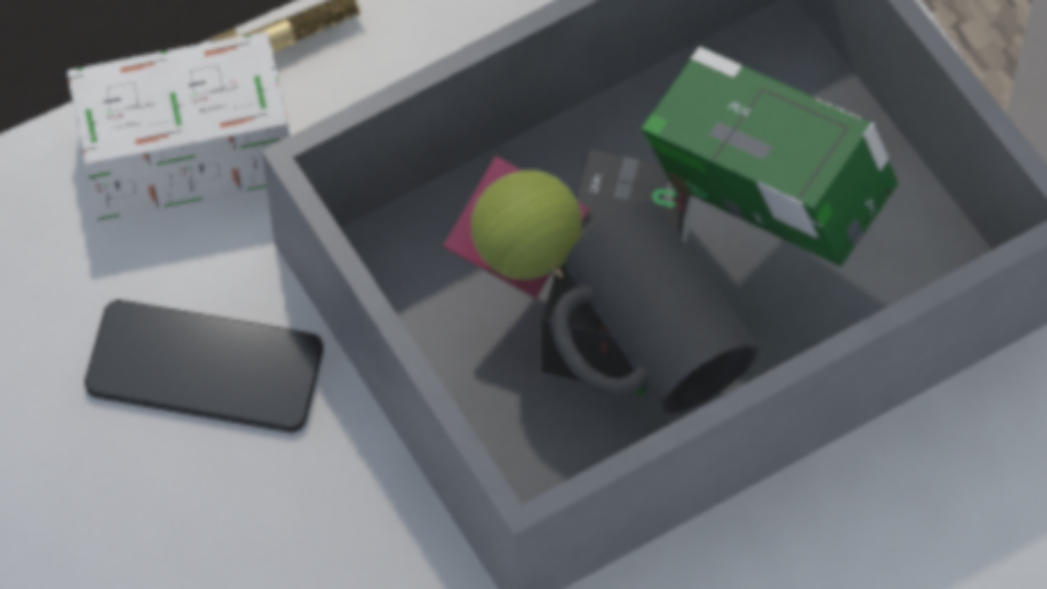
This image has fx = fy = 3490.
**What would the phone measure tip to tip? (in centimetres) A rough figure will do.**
That's around 14 centimetres.

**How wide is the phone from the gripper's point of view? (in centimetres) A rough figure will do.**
Around 7 centimetres across.

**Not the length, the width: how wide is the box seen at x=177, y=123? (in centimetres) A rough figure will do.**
My estimate is 13 centimetres.

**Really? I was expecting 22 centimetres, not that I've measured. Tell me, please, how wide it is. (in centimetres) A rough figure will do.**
13 centimetres

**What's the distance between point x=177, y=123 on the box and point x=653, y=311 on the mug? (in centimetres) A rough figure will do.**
My estimate is 35 centimetres.

